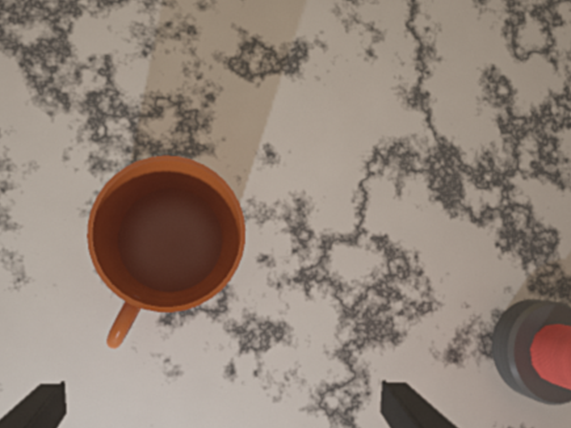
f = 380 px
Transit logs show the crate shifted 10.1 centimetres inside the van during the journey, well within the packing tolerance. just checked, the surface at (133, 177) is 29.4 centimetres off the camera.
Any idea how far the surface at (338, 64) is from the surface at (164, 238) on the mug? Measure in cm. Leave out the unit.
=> 28.9
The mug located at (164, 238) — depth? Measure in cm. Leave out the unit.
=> 38.5
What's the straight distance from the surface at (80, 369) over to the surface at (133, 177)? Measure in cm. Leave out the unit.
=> 21.3
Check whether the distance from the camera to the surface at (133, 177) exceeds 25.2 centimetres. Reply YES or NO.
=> YES
